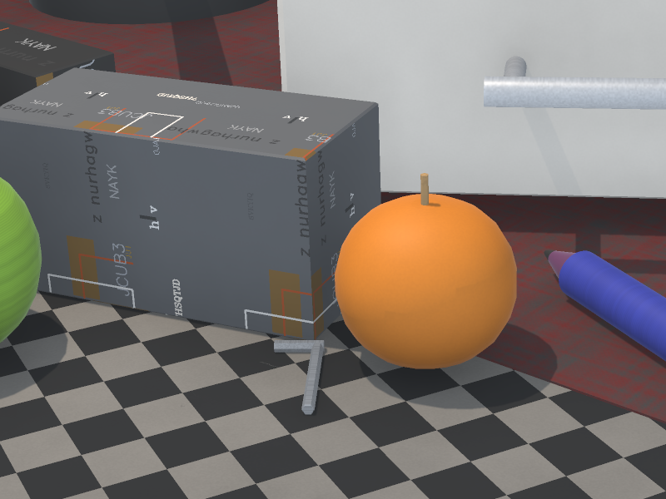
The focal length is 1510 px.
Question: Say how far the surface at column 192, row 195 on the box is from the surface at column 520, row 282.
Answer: 5 in

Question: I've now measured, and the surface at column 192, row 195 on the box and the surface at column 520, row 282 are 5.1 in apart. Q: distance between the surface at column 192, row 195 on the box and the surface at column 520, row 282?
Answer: 5.1 in

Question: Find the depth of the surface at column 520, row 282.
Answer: 22.2 in

